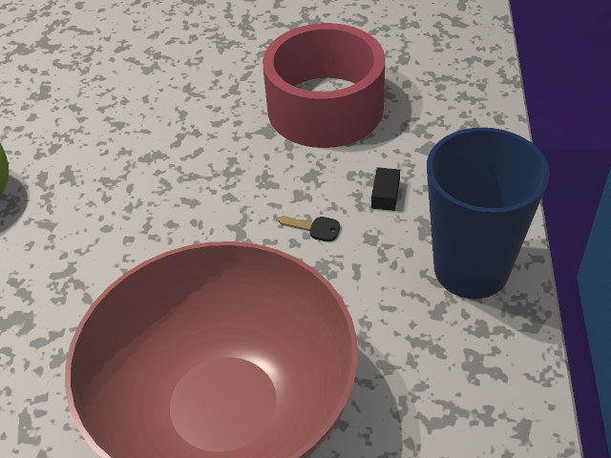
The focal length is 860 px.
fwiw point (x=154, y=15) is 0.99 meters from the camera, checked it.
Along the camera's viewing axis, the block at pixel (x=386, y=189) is 0.765 meters out.
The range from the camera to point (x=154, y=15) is 0.99 meters.
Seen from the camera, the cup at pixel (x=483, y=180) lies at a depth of 0.692 meters.
